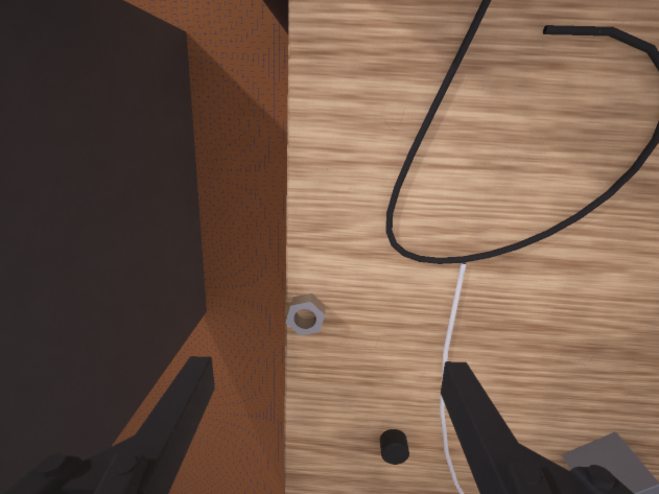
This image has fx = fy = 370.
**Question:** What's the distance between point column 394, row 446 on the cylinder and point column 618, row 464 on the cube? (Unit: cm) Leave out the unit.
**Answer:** 21.6

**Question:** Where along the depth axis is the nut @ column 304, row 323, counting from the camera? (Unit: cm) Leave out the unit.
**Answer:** 34.8

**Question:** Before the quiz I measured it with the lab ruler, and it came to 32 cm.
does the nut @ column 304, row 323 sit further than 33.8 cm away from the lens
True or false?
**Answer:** False.

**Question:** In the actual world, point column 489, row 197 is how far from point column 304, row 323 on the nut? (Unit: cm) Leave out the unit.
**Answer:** 18.1

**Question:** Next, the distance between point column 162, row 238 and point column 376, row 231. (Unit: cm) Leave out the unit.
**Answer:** 60.2

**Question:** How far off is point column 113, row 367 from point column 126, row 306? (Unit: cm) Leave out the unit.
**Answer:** 10.1

